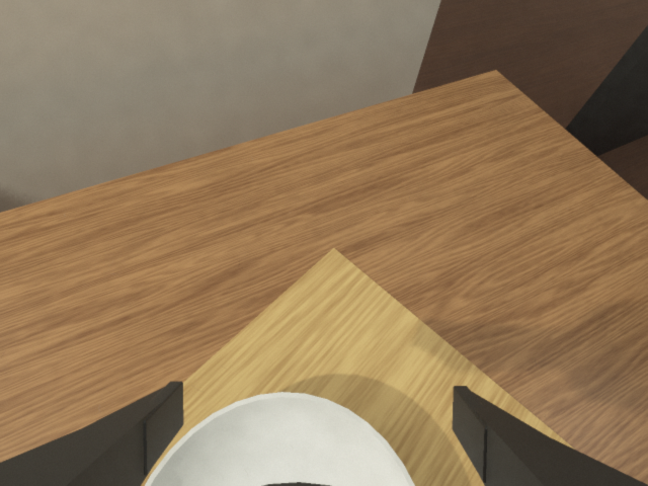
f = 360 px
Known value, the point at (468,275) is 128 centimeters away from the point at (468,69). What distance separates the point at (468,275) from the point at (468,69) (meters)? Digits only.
1.28

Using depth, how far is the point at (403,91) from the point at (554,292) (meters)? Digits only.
0.406

